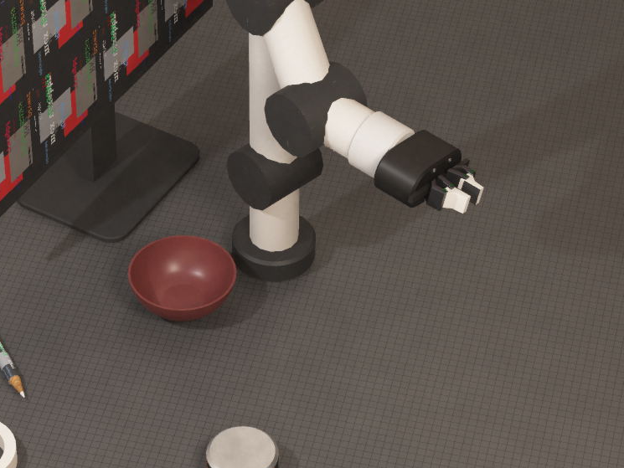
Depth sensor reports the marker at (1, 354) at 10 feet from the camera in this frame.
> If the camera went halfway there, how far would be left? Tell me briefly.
It works out to 5 feet.
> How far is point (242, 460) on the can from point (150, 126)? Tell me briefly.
2.1 feet
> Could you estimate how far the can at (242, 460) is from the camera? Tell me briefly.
That's 9.5 feet.
